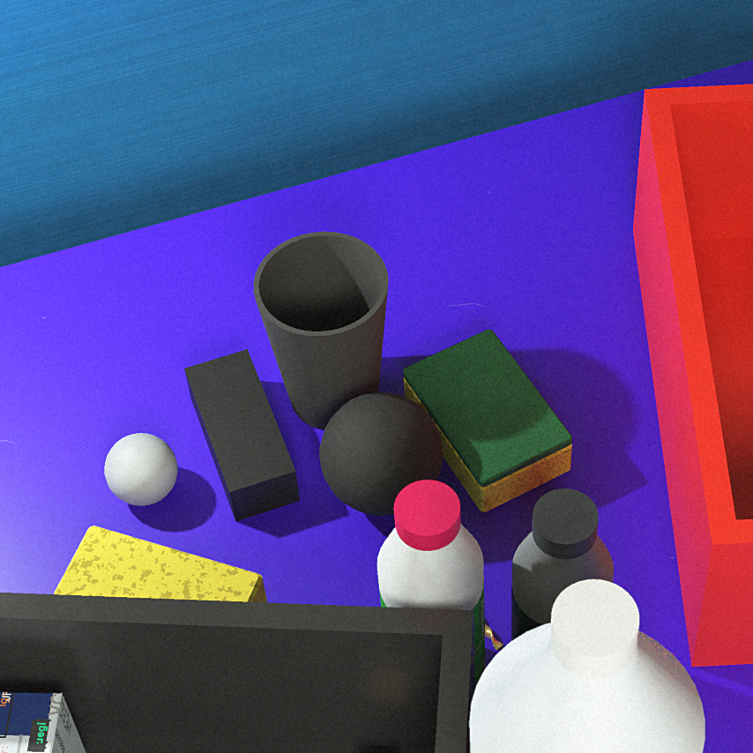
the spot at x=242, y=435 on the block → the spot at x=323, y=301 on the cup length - 3.5 inches
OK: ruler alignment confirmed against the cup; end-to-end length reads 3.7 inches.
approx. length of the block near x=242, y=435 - 3.7 inches
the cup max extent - 3.7 inches
